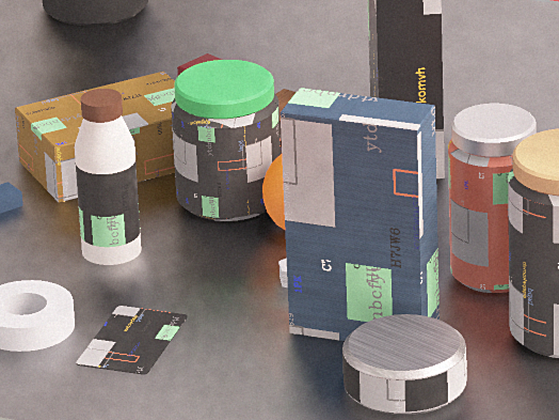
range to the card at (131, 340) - 2.6 metres
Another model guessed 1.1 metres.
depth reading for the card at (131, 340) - 2.6 metres
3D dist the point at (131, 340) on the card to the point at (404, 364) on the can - 0.2 metres
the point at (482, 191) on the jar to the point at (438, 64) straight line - 0.2 metres
